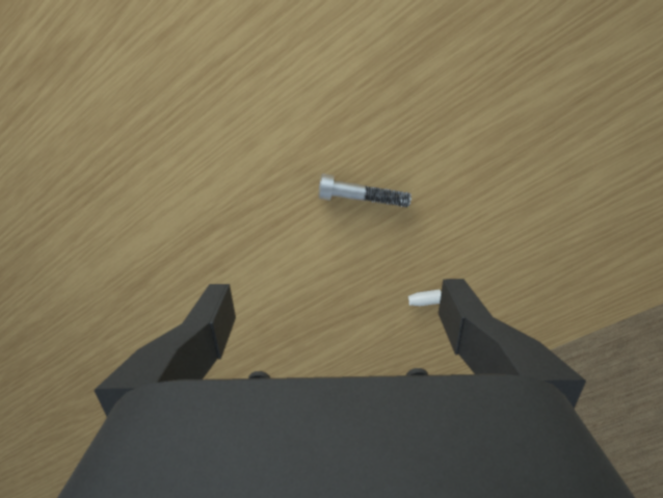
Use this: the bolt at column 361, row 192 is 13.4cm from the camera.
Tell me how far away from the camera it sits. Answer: 13.4cm
